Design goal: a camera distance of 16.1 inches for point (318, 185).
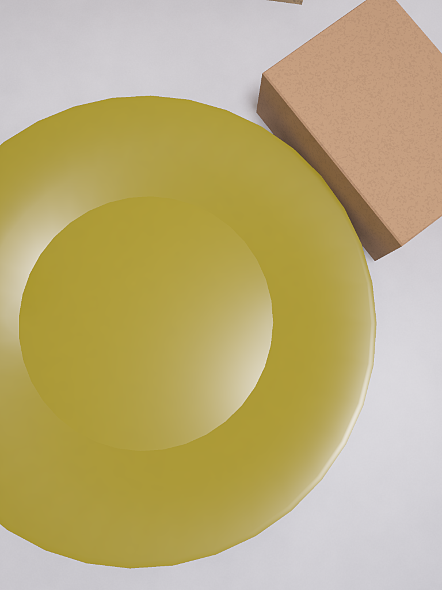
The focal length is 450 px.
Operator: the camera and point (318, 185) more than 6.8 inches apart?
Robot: Yes
